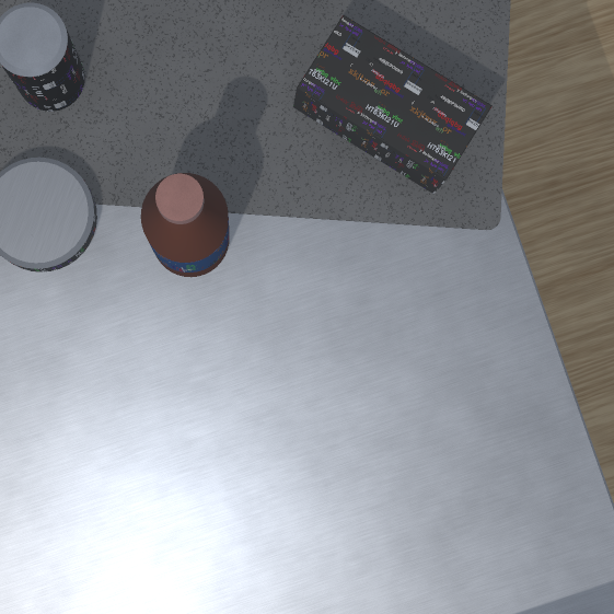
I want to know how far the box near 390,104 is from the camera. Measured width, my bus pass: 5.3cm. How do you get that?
Physical size ≈ 8.2 cm
Opposite edges: (361, 149), (417, 60)
Apparent size = √((417 - 361)² + (149 - 60)²) = 105 px
Focal length ≈ 1550 px
Distance from the camera = focal length × physical size / apparent size = 1550 × 8.2 / 105 = 121.0 cm
